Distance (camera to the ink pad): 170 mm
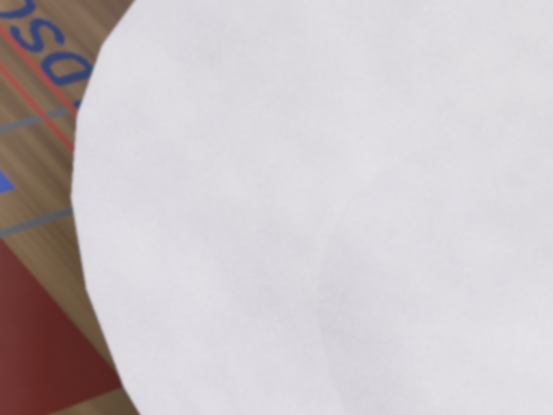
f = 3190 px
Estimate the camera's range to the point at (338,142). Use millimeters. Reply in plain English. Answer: The camera is 597 mm from the point at (338,142).
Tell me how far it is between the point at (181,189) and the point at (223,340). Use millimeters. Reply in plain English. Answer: It comes to 34 mm.
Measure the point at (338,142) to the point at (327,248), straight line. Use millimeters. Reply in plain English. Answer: They're about 27 mm apart.
